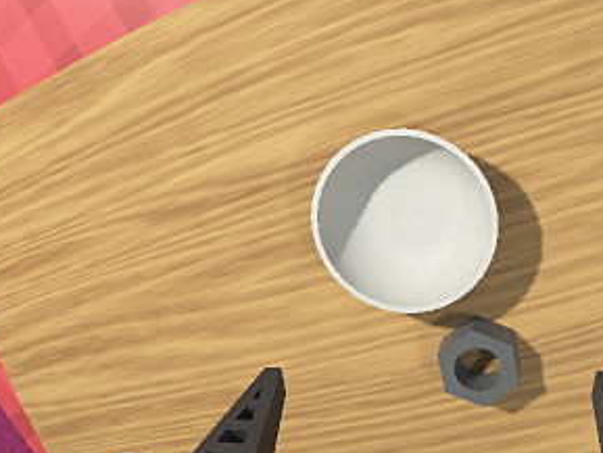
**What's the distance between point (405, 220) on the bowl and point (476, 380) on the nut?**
about 93 mm

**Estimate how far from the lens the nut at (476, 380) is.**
about 359 mm

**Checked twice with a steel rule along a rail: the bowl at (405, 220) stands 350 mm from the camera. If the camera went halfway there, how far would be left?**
175 mm

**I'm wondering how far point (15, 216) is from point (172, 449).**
about 180 mm

